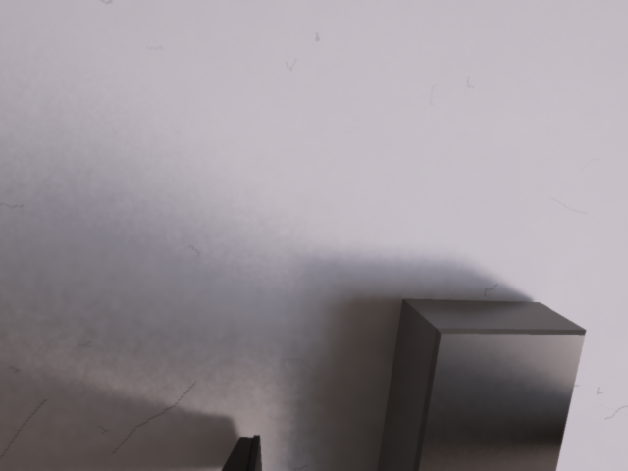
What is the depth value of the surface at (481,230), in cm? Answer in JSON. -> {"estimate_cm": 12.7}
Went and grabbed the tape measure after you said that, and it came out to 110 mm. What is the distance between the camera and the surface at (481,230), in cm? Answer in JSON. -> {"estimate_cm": 11}
